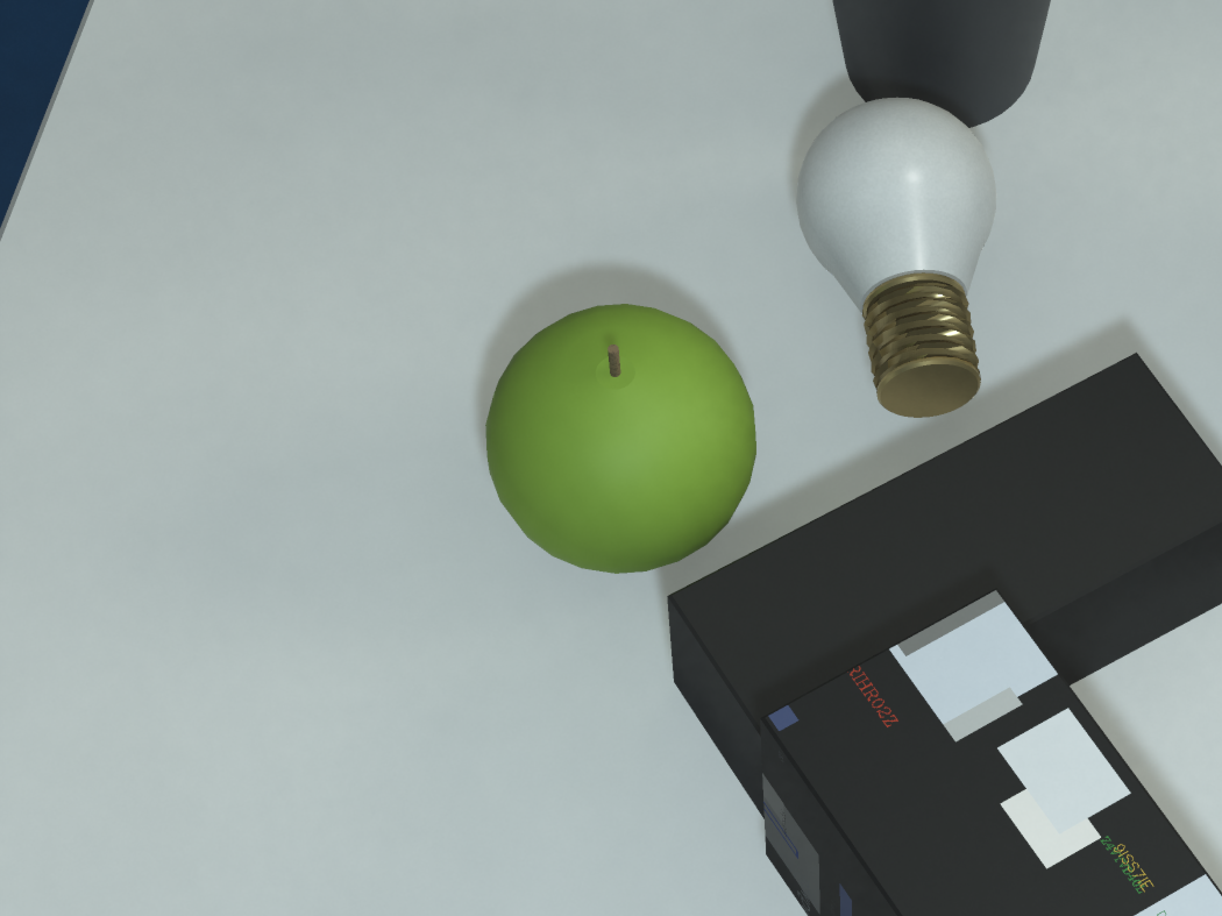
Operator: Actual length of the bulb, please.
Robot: 7.6 cm
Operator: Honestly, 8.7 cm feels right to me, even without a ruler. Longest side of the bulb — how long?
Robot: 7.6 cm
